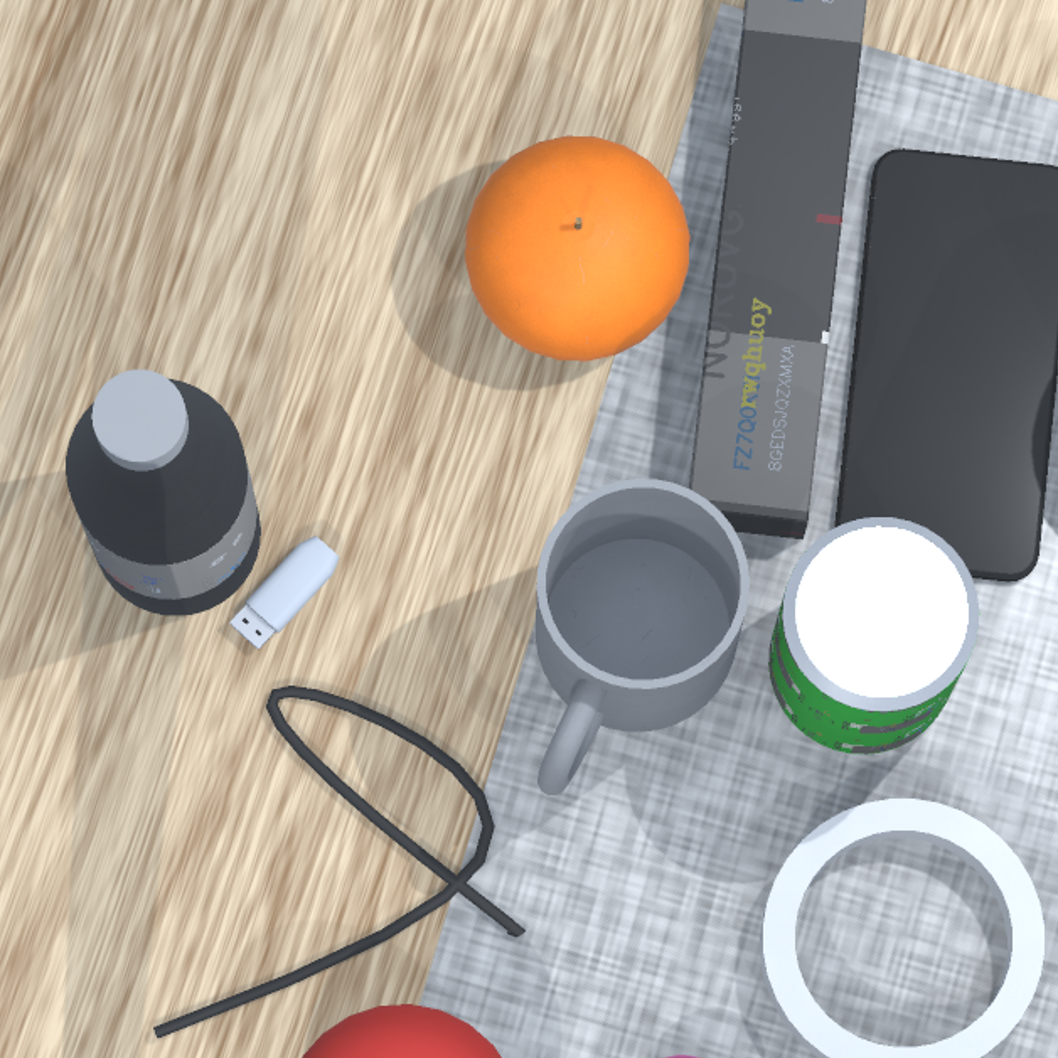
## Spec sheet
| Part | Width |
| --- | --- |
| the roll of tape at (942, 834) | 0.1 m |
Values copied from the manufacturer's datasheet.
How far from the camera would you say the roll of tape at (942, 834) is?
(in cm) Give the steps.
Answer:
Actual size = 10.0 cm (from the question)
Opposite edges: (800, 1041), (1001, 840)
Size in the image = sqrt((1001 - 800)**2 + (1041 - 840)**2) = 284 px
Focal length ~ 6260 px
Distance = focal length * actual size / size in the image = 6260 * 10.0 / 284 = 220.4 cm
